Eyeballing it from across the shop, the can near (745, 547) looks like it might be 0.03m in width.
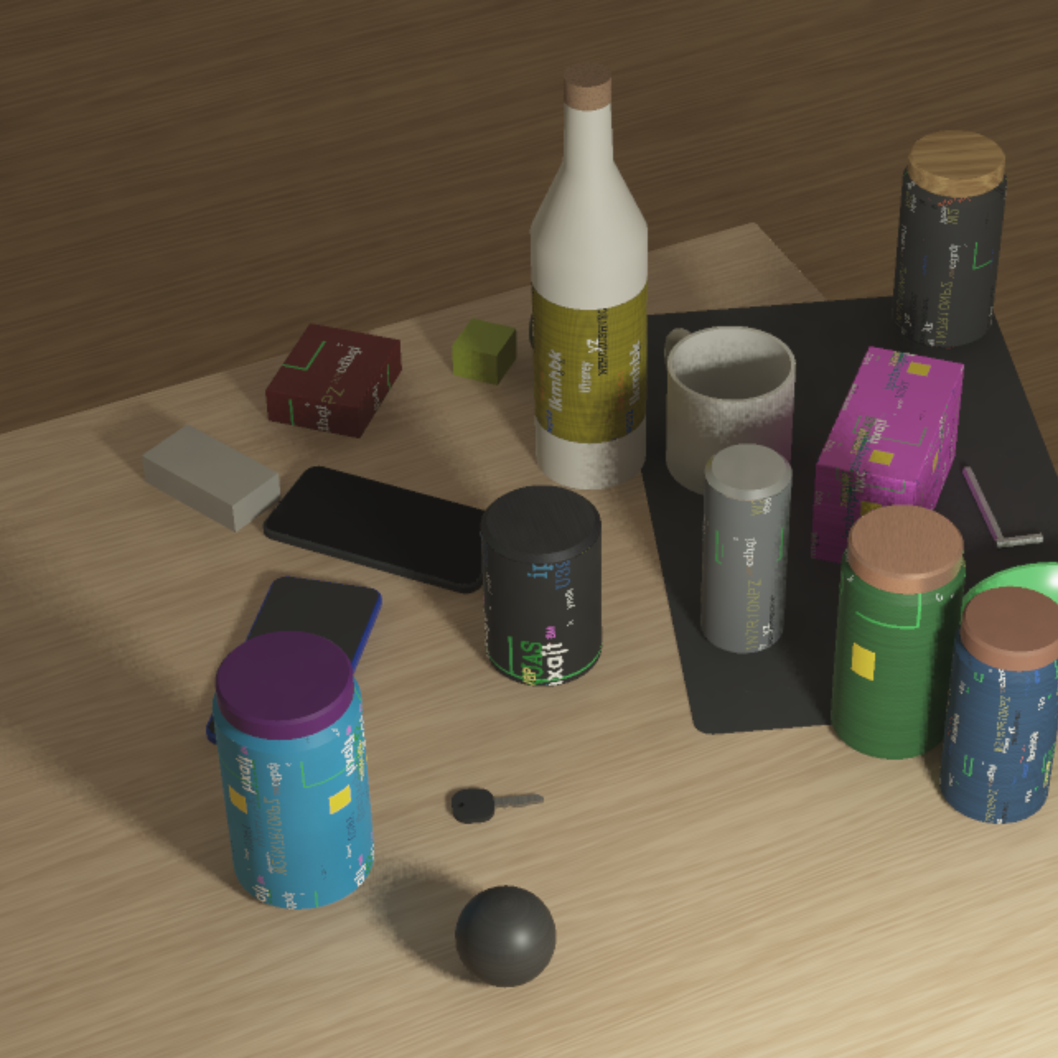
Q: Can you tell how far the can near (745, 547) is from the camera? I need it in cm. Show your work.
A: True span ≈ 5.2 cm
Endpoints: (702, 546), (786, 549)
Span in the image = √((786 - 702)² + (549 - 546)²) = 84 px
Focal length ≈ 2730 px
Distance from the camera = focal length × true span / span in the image = 2730 × 5.2 / 84 = 169.0 cm
